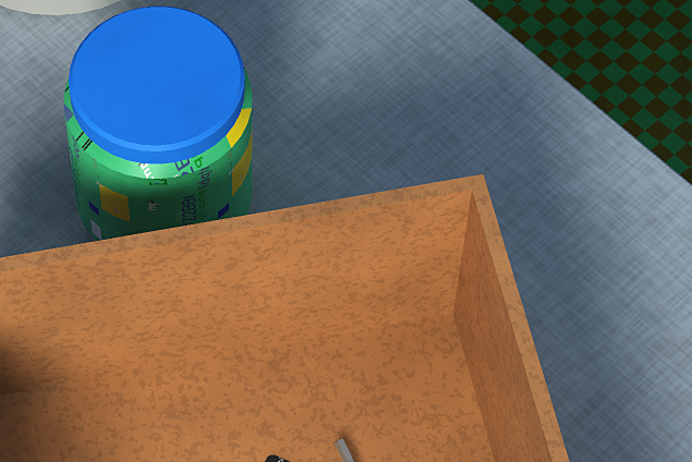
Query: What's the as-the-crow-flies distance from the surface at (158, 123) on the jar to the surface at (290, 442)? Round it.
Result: Approximately 0.17 meters
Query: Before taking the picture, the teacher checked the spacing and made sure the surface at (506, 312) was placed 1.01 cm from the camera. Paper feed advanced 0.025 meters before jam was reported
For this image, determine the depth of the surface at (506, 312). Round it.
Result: I think there's been a mix-up: it looks like 1.01 meters, not 1.01 cm.
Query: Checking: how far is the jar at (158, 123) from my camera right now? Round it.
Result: Approximately 1.06 meters
